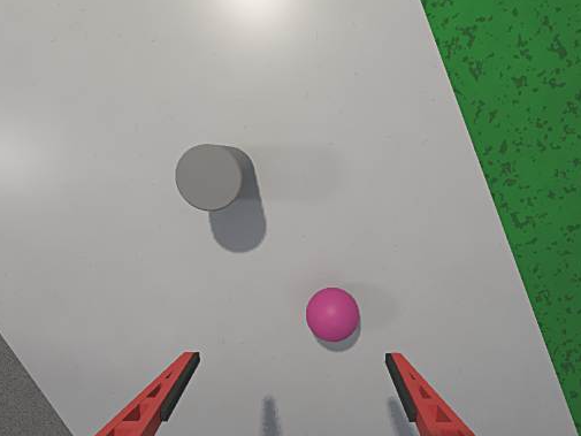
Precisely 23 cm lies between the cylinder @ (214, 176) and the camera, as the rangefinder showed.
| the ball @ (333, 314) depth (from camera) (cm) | 26.7 |
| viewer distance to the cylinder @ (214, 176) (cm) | 23 |
